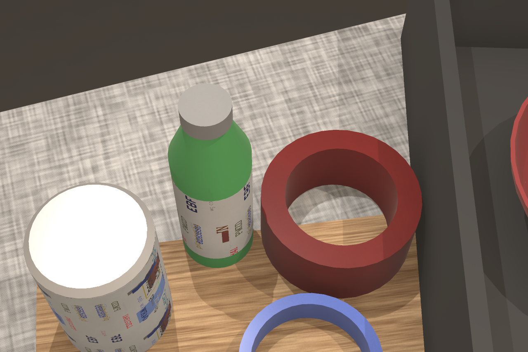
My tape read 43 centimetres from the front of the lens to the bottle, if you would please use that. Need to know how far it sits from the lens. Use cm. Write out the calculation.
Depth = 43.0 cm (from the question)
No estimate is needed, so the answer is 43.0 cm.
